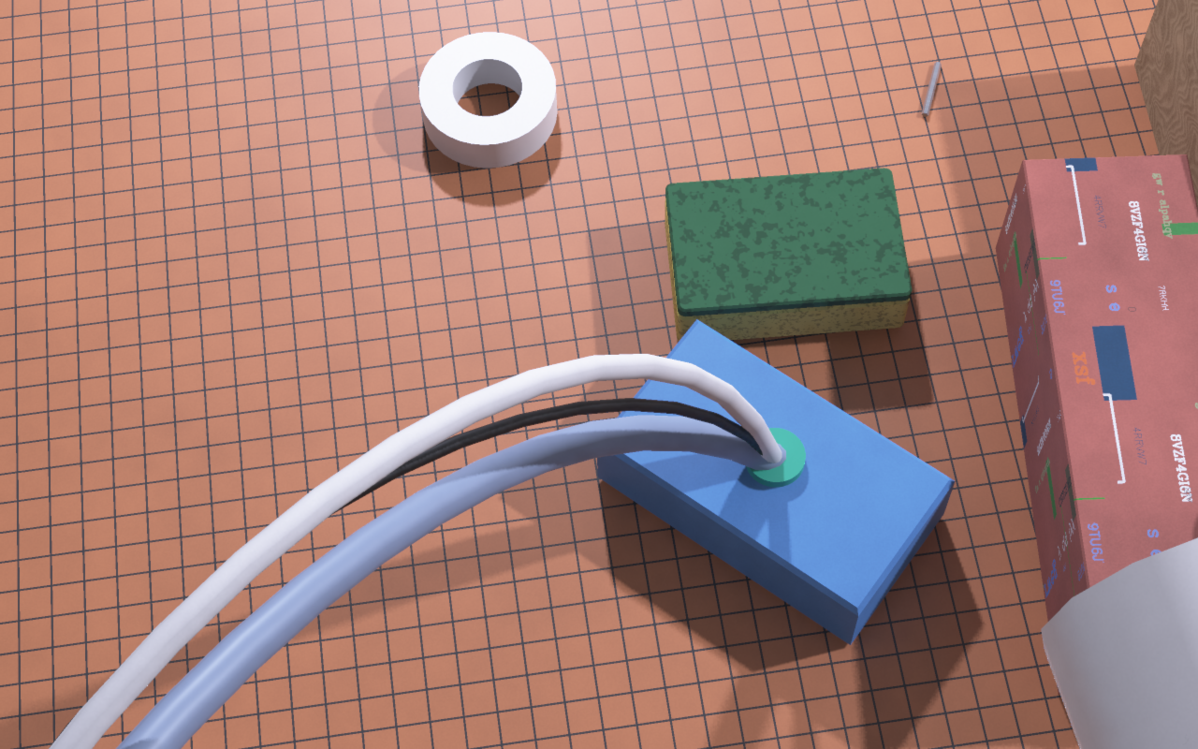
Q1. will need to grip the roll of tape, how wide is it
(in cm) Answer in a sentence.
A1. Width-wise, the roll of tape comes in at 6.1 centimetres.

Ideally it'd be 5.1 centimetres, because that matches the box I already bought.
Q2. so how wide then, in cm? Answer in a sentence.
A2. In reality, the roll of tape is 6.1 centimetres wide.

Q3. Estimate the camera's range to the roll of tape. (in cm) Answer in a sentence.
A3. The roll of tape is at a depth of 91.6 centimetres.

